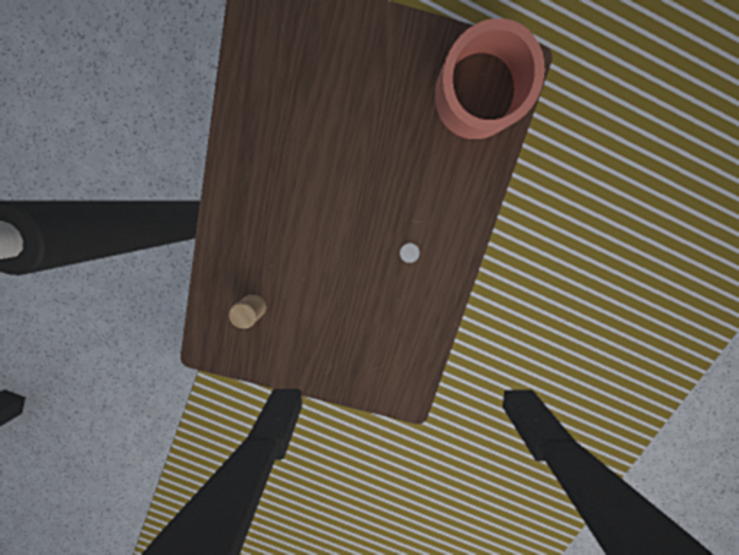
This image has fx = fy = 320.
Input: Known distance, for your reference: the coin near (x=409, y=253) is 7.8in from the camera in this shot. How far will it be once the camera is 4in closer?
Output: 3.8in
